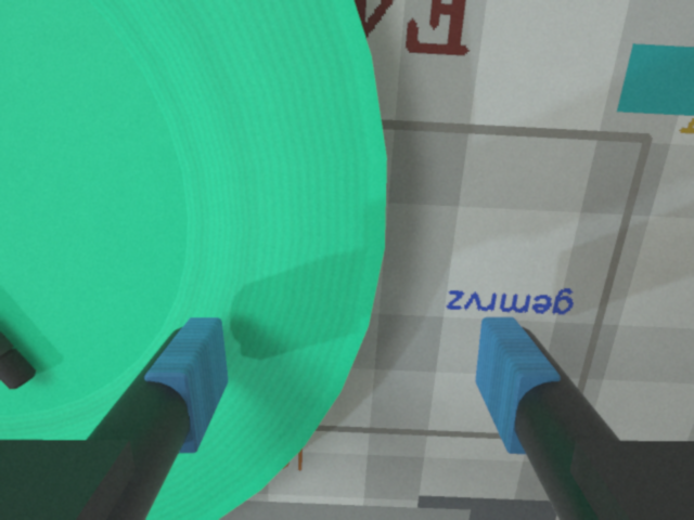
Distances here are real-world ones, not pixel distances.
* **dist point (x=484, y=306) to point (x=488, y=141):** 5 cm
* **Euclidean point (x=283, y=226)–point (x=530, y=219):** 7 cm
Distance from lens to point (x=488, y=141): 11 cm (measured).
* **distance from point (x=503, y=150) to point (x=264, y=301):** 7 cm
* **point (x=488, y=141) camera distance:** 11 cm
